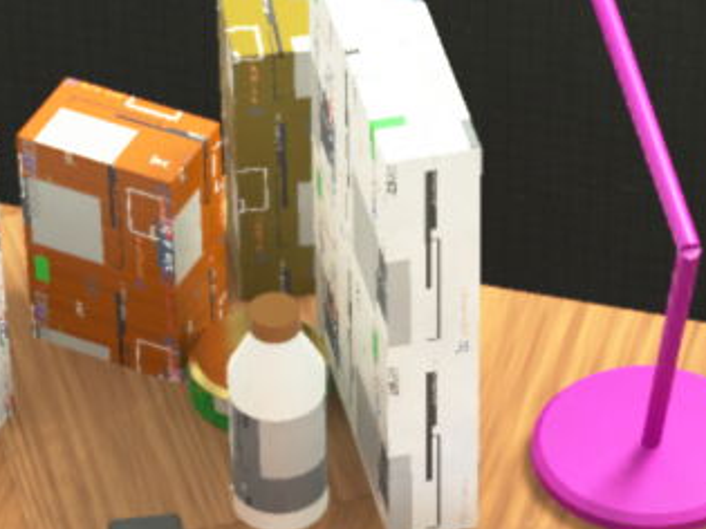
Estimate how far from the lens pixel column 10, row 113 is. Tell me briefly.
Close to 3.26 m.
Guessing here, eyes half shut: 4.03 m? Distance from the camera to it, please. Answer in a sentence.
The depth is 3.26 m.
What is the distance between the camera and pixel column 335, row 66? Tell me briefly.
Close to 2.54 m.
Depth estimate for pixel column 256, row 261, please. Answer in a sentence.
The depth is 2.76 m.
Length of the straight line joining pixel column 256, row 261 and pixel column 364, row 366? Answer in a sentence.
It comes to 0.18 m.
